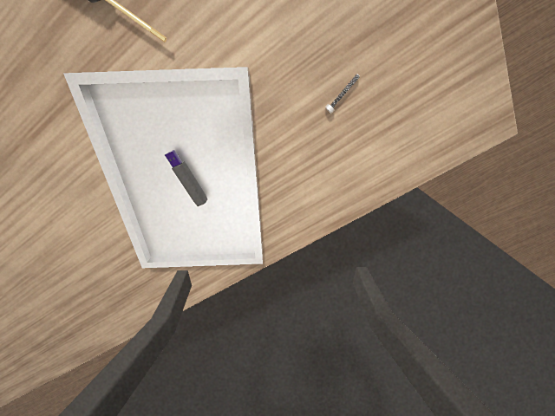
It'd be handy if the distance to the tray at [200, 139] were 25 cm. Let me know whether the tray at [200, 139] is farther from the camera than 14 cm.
yes
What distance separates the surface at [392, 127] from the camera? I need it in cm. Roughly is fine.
20 cm
